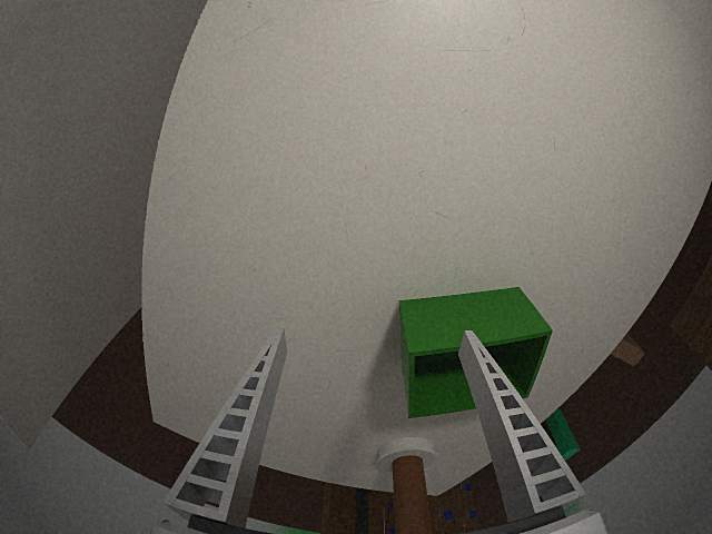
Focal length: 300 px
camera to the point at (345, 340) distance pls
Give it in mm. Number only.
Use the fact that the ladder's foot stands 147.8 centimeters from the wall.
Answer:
291
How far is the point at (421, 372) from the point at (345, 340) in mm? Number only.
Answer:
84
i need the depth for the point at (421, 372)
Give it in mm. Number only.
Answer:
289
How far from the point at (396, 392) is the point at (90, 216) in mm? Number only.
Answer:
507
